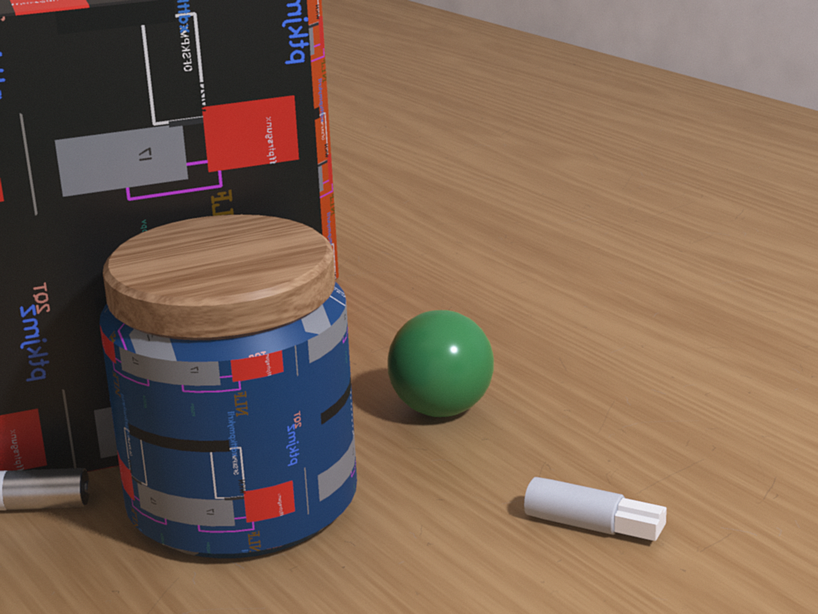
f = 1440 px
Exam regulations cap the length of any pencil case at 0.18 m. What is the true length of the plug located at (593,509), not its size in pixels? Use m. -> 0.049 m
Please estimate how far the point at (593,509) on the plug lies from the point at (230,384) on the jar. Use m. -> 0.133 m
